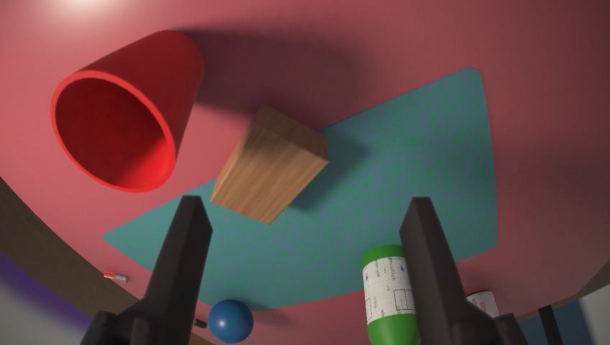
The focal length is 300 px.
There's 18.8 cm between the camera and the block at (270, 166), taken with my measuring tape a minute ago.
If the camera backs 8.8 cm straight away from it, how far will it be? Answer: 27.6 cm
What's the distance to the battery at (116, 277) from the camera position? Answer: 37.5 cm
